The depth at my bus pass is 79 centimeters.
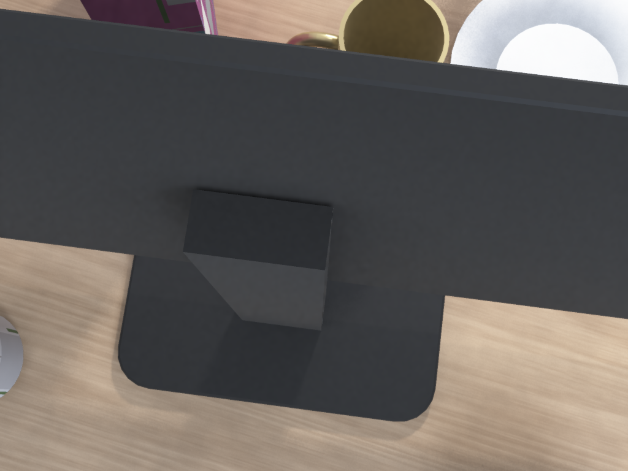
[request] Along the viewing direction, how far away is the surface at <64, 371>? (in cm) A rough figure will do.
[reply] 60 centimeters
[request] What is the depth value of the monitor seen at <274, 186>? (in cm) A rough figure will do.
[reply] 32 centimeters
